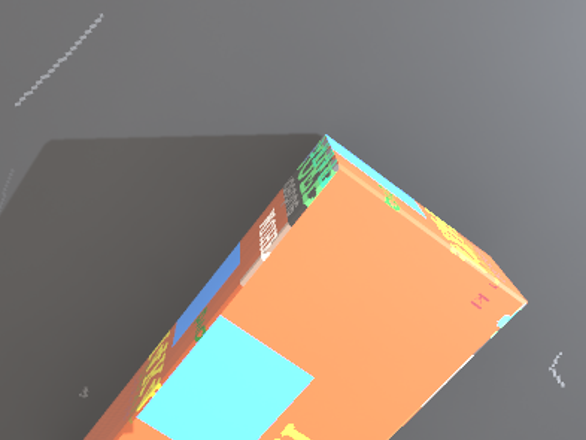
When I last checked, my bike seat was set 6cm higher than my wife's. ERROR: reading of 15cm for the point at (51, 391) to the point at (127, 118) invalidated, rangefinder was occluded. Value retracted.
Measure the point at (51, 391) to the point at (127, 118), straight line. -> 8cm
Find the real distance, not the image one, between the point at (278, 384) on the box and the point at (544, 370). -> 8cm
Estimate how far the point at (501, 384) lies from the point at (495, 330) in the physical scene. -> 4cm
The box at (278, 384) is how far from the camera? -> 16cm
